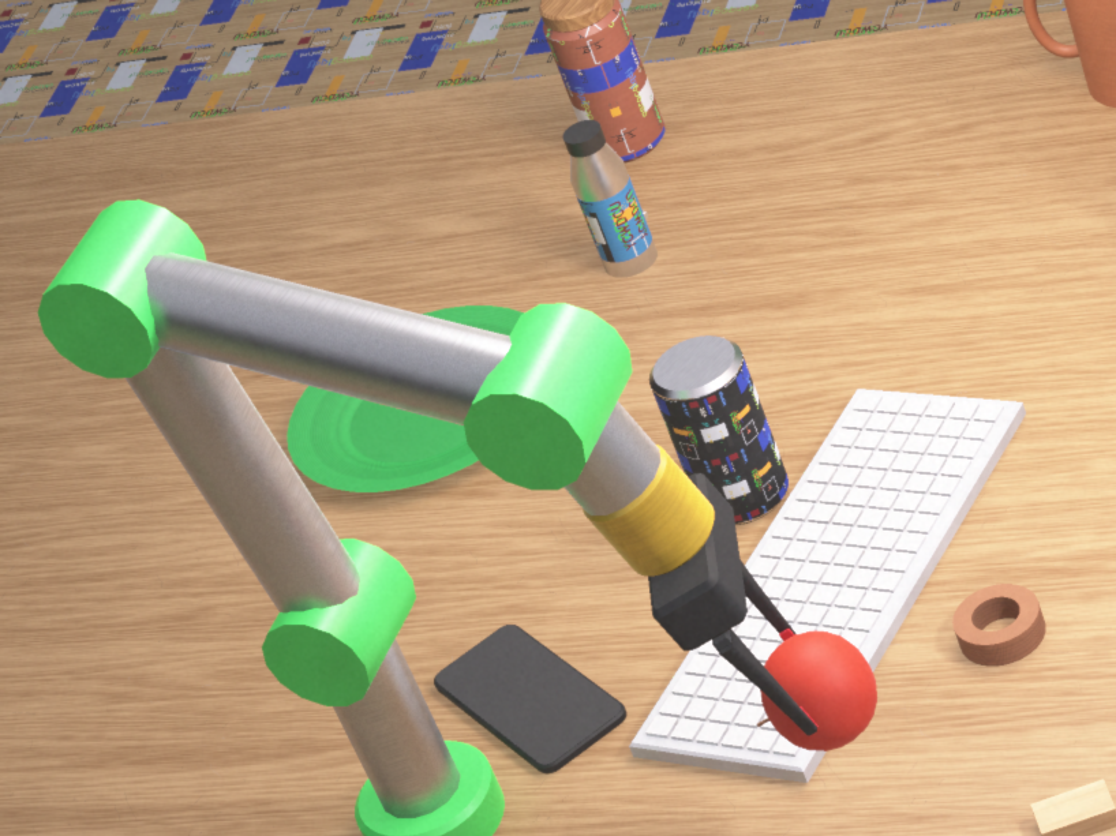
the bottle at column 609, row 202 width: 0.04 m
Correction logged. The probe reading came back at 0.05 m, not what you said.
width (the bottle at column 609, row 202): 0.05 m
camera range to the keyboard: 2.86 m
